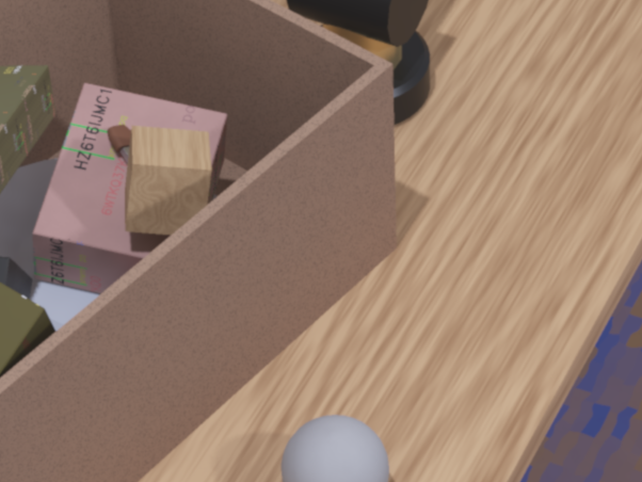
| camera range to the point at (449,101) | 1.76 m |
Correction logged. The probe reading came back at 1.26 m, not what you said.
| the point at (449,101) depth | 1.26 m |
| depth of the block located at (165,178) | 1.08 m |
